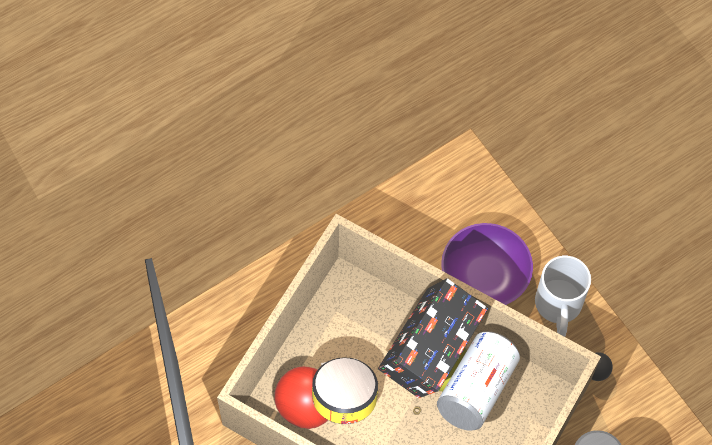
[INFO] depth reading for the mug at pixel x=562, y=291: 7.9 ft
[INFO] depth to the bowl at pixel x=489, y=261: 7.9 ft
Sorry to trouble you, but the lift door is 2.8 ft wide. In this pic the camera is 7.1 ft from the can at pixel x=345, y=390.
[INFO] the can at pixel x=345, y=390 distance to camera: 7.1 ft
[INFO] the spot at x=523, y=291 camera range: 7.6 ft
